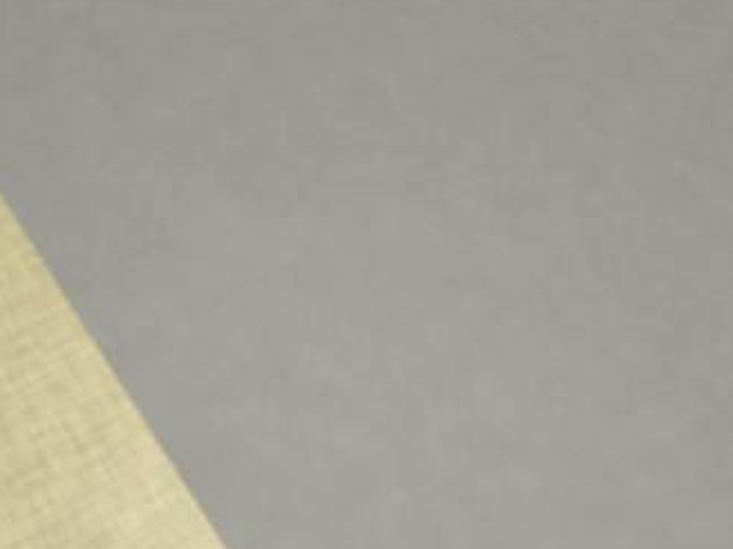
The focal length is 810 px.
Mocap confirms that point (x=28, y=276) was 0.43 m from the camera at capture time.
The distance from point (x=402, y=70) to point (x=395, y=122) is 0.156 m.
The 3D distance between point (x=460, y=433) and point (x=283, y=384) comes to 0.322 m.
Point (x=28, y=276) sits 0.43 m from the camera.
